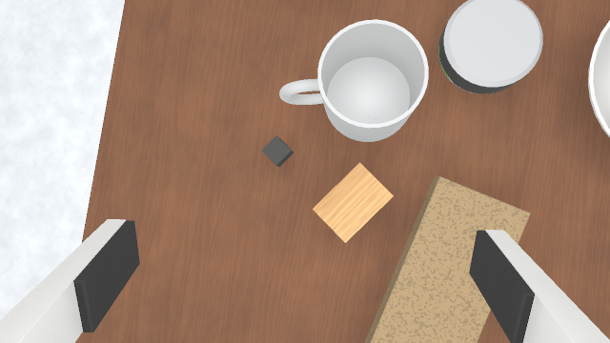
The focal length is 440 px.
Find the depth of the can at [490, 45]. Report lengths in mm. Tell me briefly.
Close to 385 millimeters.
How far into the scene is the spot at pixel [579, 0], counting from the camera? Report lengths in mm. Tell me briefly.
413 millimeters or so.
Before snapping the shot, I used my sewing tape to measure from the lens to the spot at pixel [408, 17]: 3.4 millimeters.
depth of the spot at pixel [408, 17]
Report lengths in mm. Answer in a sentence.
It looks closer to 429 millimeters, so I'd double-check that 3.4 millimeters.
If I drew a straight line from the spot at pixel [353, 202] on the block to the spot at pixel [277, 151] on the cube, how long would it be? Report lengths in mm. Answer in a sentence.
That's roughly 85 millimeters.
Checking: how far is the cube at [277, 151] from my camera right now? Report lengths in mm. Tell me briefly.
Around 413 millimeters.
